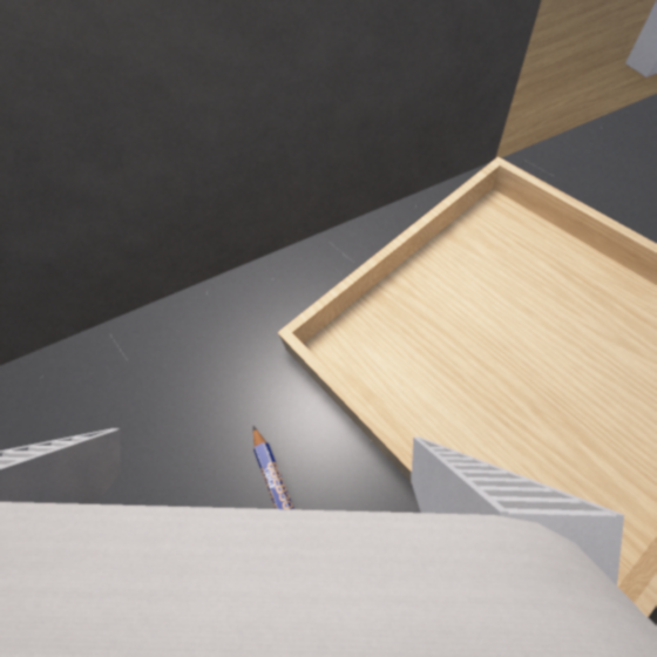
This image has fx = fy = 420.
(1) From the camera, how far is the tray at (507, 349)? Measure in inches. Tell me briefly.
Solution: Looks like 11.3 in.
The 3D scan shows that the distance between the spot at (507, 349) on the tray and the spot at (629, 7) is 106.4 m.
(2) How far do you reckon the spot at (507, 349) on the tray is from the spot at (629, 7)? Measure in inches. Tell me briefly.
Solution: I think there's been a mix-up: it looks like 106.4 in, not 106.4 m.
